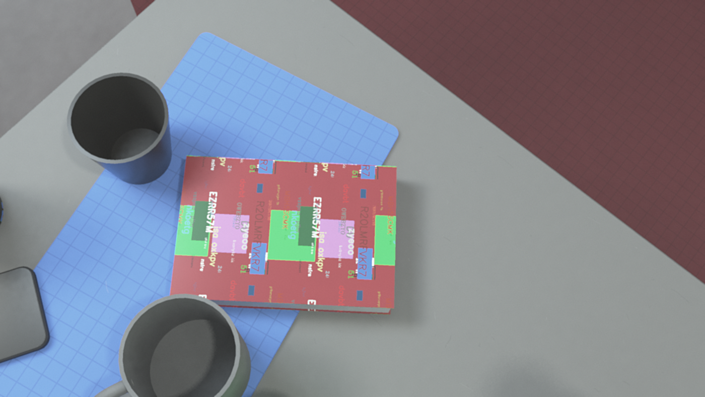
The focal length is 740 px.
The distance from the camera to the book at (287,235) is 63cm.
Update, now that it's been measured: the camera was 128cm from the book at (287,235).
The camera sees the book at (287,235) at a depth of 128cm.
